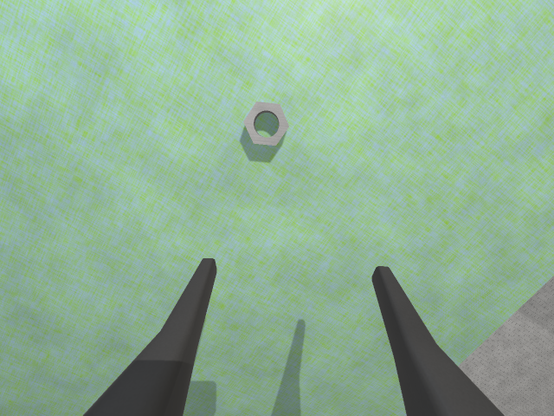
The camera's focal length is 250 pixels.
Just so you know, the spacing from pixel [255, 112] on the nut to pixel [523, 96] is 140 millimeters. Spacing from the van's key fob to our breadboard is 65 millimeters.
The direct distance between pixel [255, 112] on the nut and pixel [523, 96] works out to 140 millimeters.
